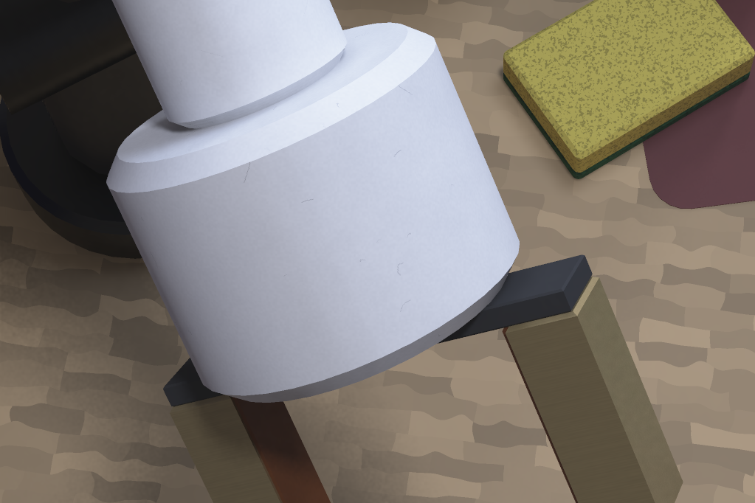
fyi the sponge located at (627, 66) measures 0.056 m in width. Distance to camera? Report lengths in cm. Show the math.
Real size = 5.6 cm (your figure)
Endpoints: (591, 2), (666, 127)
Apparent size = √((666 - 591)² + (127 - 2)²) = 146 px
Focal length ≈ 2080 px
Distance = focal length · real size / apparent size = 2080 · 5.6 / 146 = 79.8 cm
